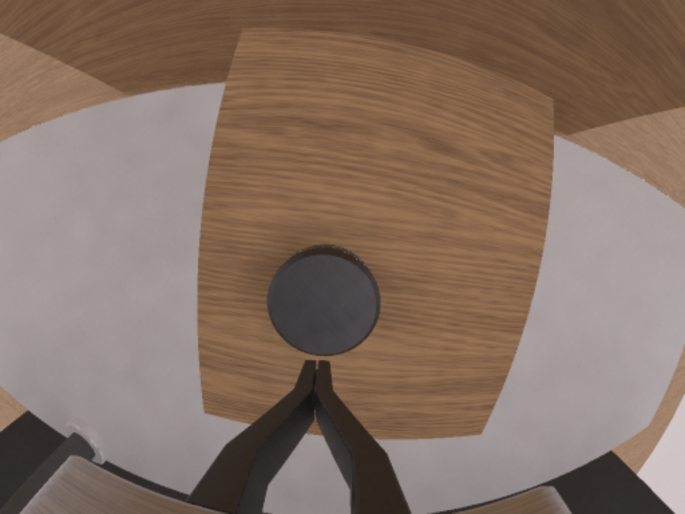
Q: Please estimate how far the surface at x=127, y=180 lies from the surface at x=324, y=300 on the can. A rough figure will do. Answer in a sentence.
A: The distance from the surface at x=324, y=300 on the can to the surface at x=127, y=180 is 23 centimeters.
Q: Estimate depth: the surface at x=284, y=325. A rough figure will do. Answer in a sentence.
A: The distance between the lens and the surface at x=284, y=325 is 20 centimeters.
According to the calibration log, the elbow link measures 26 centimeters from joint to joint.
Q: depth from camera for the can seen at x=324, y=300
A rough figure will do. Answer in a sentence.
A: The distance from the camera to the can seen at x=324, y=300 is 20 centimeters.
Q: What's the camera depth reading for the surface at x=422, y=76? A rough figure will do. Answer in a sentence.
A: The z-distance from the camera to the surface at x=422, y=76 is 21 centimeters.
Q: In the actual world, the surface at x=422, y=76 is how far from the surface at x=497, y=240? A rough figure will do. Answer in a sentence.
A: The distance from the surface at x=422, y=76 to the surface at x=497, y=240 is 16 centimeters.
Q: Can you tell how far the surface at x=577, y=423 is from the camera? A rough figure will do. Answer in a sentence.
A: The camera depth at the surface at x=577, y=423 is 28 centimeters.
